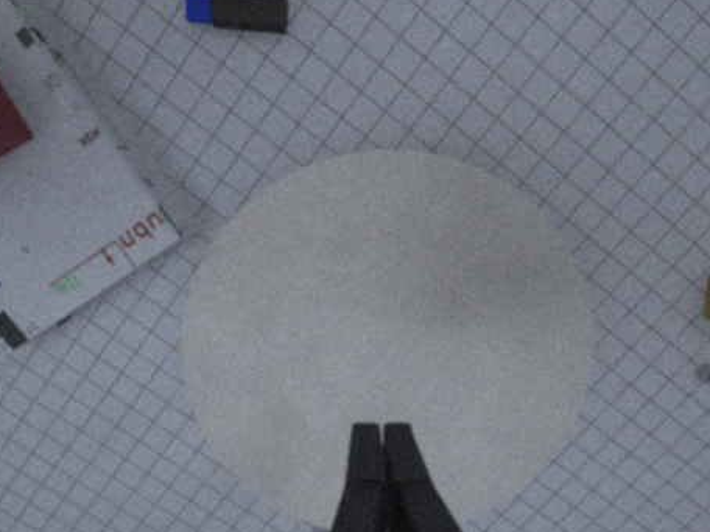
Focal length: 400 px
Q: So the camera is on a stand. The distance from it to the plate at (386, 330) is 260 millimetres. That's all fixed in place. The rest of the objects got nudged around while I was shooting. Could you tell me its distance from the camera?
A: 260 millimetres
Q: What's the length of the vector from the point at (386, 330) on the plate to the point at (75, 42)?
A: 254 millimetres
